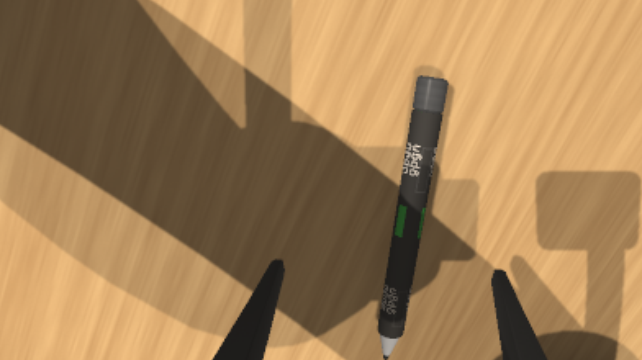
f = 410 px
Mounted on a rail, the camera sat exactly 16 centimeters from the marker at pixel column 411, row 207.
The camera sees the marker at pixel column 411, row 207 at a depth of 16 centimeters.
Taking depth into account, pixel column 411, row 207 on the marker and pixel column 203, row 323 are 11 centimeters apart.
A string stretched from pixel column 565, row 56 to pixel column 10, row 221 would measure 23 centimeters.
